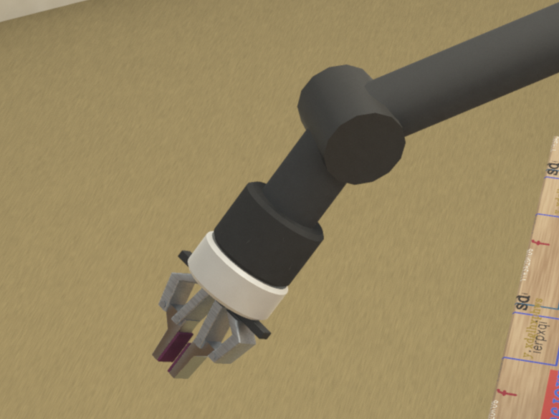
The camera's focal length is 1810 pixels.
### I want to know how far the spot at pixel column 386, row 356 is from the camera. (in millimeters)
Roughly 2762 mm

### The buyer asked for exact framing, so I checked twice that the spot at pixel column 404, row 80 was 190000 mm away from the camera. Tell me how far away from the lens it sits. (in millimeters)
190000 mm can't be right. It looks like about 1157 mm.

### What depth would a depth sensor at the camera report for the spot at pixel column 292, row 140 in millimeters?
Roughly 3227 mm

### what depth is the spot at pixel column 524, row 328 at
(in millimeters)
Roughly 1563 mm

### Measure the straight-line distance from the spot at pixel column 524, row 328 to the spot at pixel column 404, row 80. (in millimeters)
Roughly 465 mm

